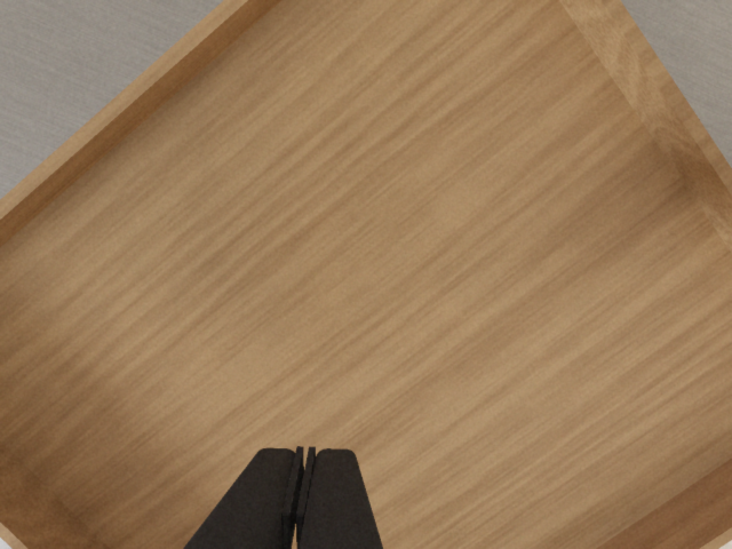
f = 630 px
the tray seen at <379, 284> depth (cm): 13.5
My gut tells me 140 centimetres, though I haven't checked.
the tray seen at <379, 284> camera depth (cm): 13.5
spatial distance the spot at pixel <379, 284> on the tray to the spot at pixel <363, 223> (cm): 1.4
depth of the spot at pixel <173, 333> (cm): 13.7
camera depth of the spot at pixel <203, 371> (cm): 13.9
